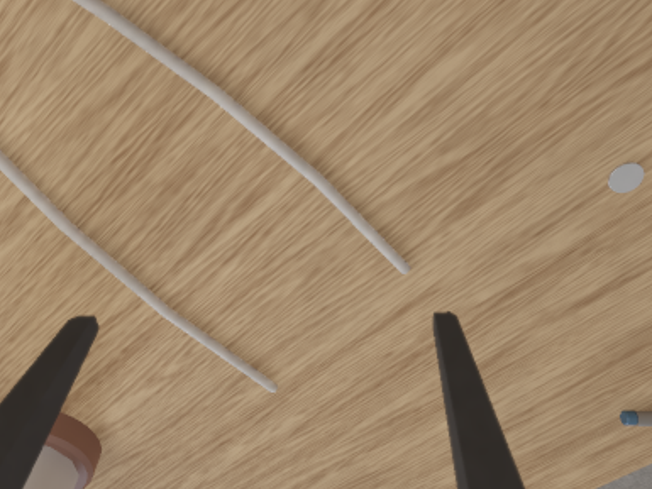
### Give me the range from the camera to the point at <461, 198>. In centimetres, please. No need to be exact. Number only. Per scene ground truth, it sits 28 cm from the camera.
28

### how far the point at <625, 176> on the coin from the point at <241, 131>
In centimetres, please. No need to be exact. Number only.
20

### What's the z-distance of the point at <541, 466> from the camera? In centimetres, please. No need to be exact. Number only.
44

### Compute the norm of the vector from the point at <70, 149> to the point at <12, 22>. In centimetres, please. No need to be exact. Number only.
6

